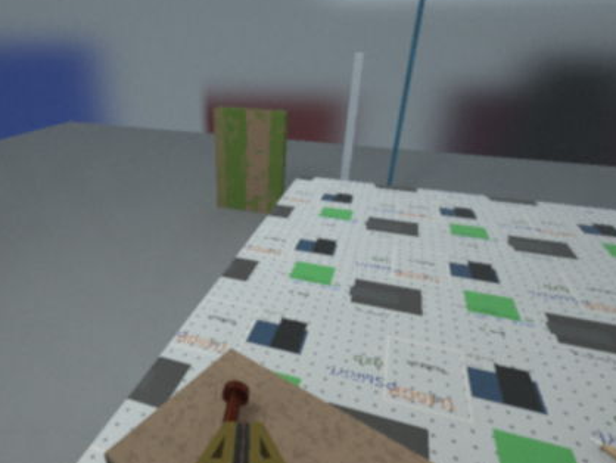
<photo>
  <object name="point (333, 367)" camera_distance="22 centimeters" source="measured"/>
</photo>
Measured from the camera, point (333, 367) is 22 centimeters away.
